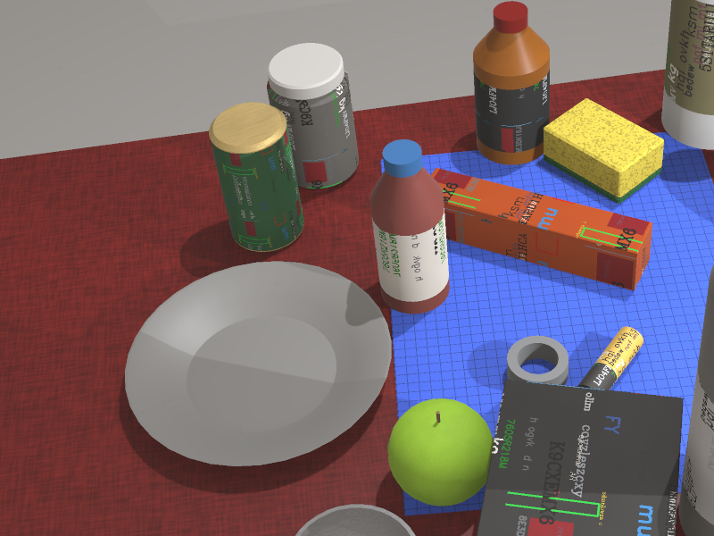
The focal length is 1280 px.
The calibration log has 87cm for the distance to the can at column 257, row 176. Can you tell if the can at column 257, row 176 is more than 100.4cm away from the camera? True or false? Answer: False.
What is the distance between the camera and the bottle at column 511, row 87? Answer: Depth: 91.3cm.
